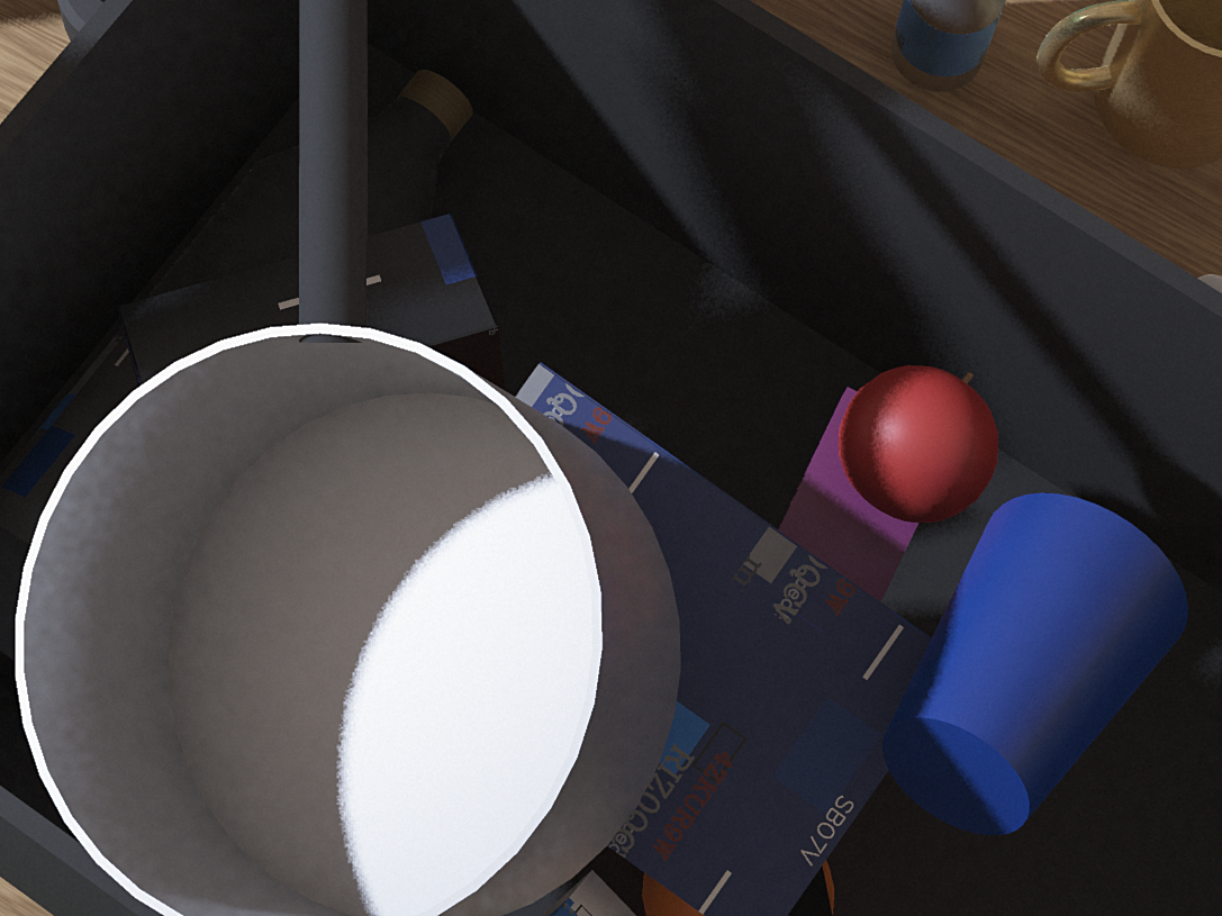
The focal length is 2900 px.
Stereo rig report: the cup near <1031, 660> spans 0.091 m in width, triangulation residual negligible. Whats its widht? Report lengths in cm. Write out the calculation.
Real size = 9.1 cm, as given
No estimate is needed, so the answer is 9.1 cm.
